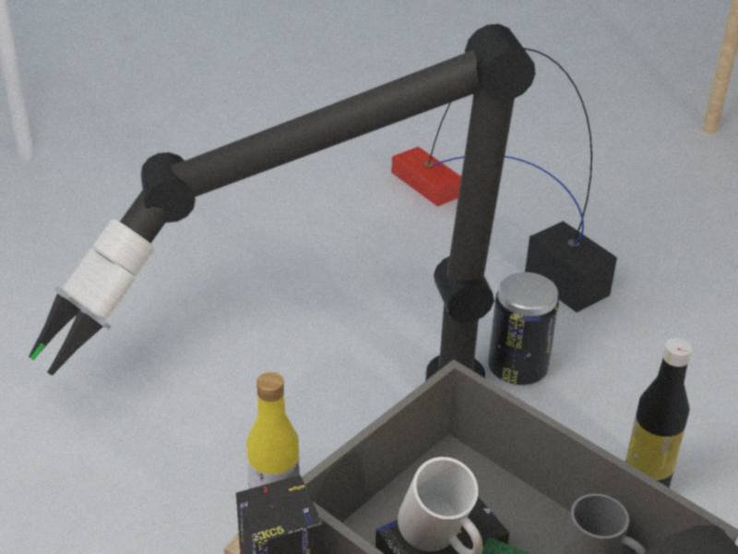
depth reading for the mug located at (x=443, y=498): 1.3 m
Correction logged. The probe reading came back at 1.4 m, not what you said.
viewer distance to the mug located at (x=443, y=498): 1.4 m
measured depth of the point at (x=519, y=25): 2.6 m
